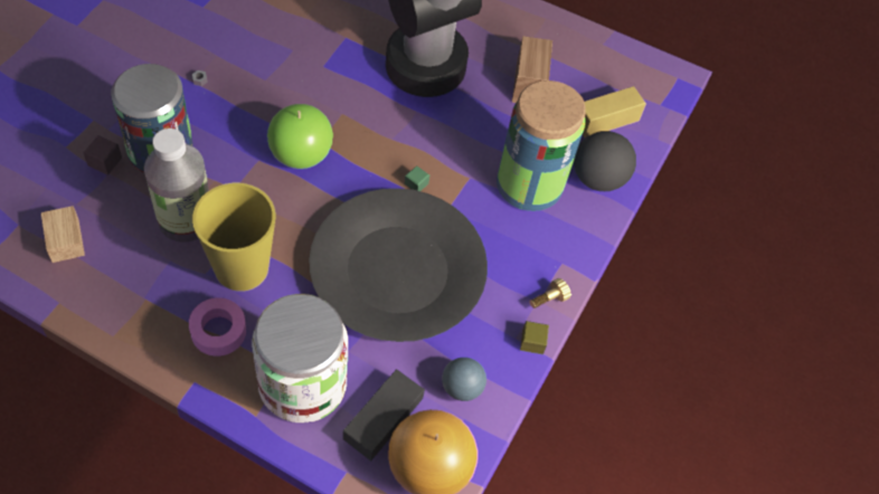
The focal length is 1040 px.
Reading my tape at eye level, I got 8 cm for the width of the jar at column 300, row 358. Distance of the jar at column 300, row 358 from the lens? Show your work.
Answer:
True size ≈ 8.0 cm (your figure)
Endpoints: (254, 358), (346, 358)
Size in pixels = 346 - 254 = 92 px
Depth = focal length · true size / size in pixels = 1040 · 8.0 / 92 = 90.4 cm
